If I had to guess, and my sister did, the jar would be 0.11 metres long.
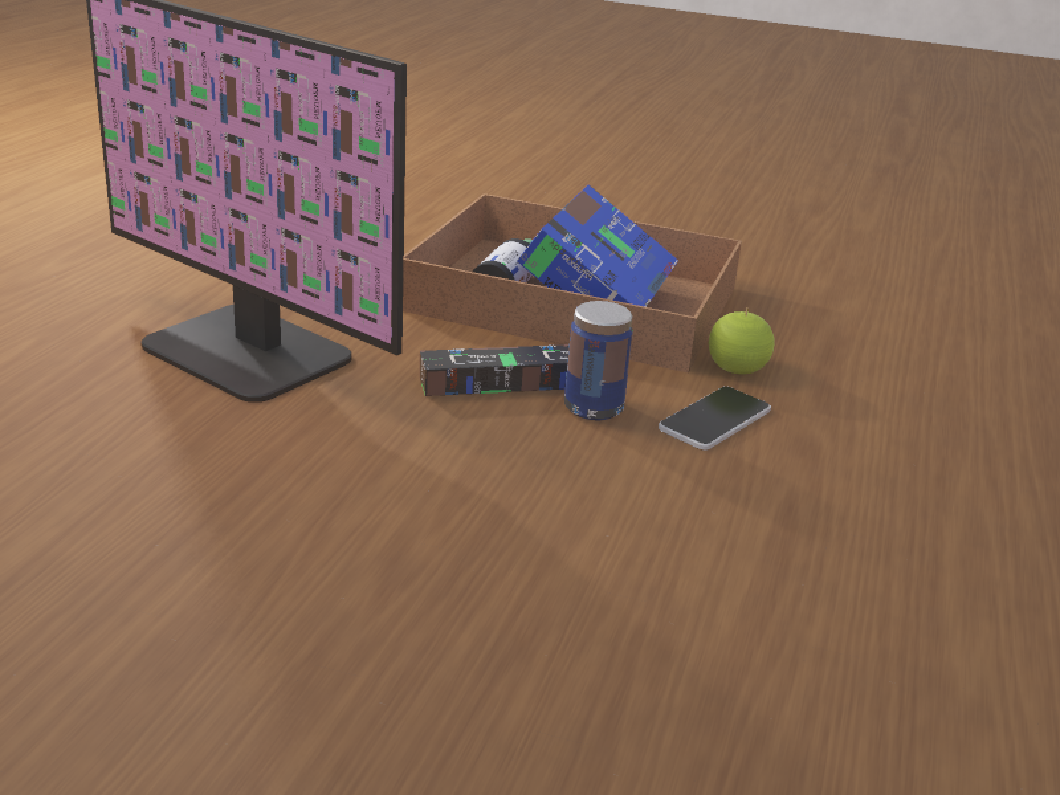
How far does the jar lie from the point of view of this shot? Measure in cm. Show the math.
Real size ≈ 13.6 cm
Edge pixels: (592, 419), (605, 301)
Apparent size = √((605 - 592)² + (419 - 301)²) = 119 px
Focal length ≈ 1180 px
Distance = focal length · real size / apparent size = 1180 · 13.6 / 119 = 134.9 cm
